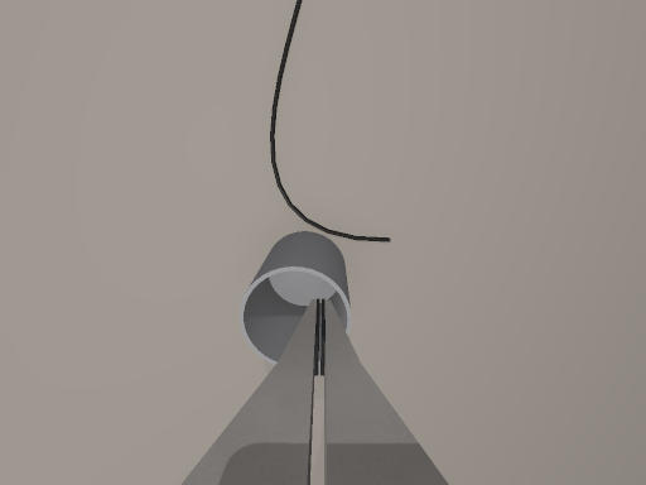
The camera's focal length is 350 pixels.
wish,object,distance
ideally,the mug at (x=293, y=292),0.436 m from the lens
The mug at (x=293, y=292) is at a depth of 0.341 m.
